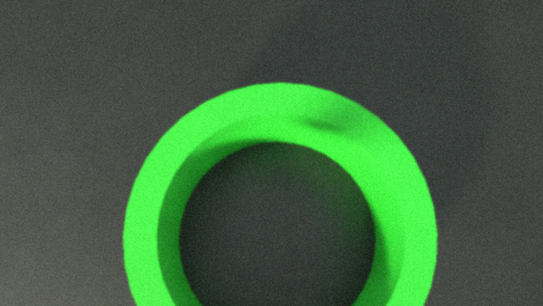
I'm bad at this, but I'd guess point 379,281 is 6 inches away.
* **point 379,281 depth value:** 7.9 inches
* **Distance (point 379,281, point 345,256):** 1 inch
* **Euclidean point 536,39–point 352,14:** 3.1 inches
